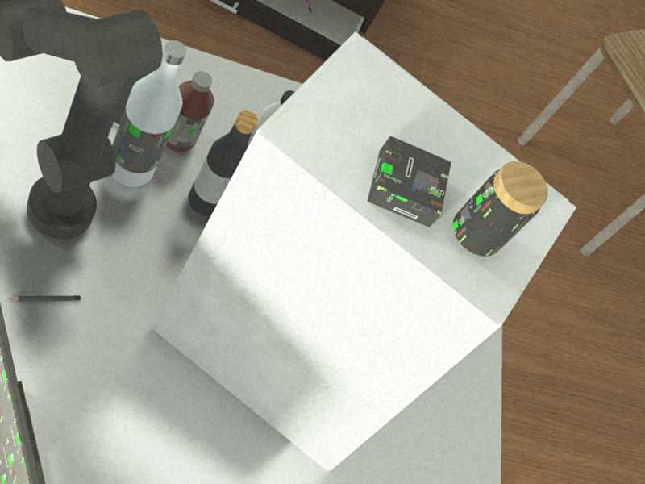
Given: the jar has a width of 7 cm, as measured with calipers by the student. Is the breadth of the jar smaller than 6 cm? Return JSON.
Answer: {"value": false}
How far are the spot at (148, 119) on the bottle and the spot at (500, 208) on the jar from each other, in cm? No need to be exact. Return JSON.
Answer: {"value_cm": 72}
